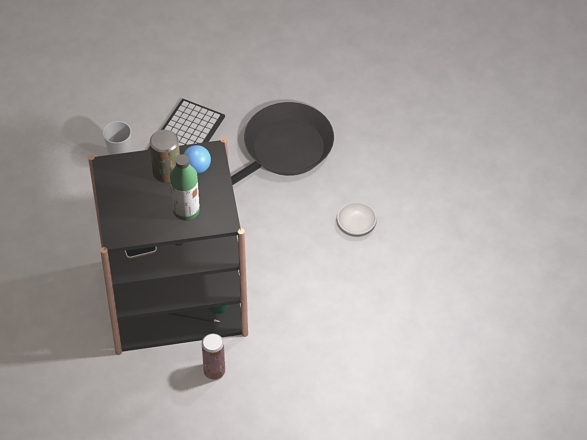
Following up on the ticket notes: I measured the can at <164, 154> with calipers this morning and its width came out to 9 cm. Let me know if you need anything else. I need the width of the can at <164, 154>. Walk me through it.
Physical size ≈ 9.0 cm, as given
So the width is 9.0 cm.
